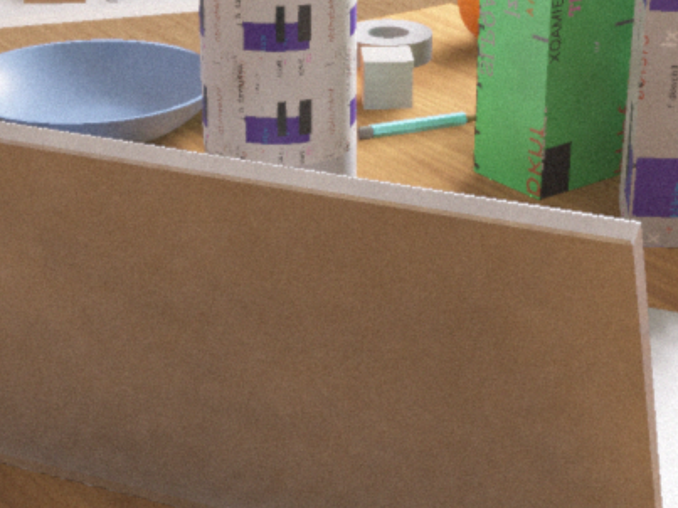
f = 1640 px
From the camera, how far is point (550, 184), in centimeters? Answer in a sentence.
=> Measured from the camera, point (550, 184) is 97.4 cm away.
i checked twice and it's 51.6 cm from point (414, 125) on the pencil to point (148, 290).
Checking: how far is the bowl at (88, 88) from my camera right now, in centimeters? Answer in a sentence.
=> Measured from the camera, the bowl at (88, 88) is 104.7 cm away.
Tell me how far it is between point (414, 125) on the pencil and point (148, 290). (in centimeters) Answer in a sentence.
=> Measured point to point, point (414, 125) on the pencil and point (148, 290) are 51.6 cm apart.
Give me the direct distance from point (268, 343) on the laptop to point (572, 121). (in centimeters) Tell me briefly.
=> Straight-line distance, point (268, 343) on the laptop to point (572, 121): 43.6 cm.
